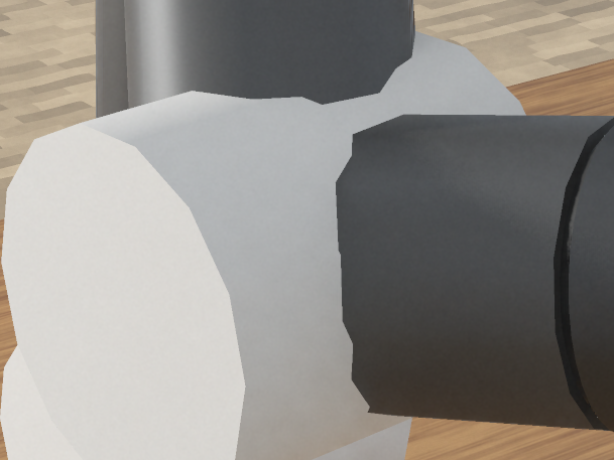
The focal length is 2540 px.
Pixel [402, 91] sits 48.1 cm from the camera.
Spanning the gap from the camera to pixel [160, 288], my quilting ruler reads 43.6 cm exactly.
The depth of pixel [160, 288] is 43.6 cm.
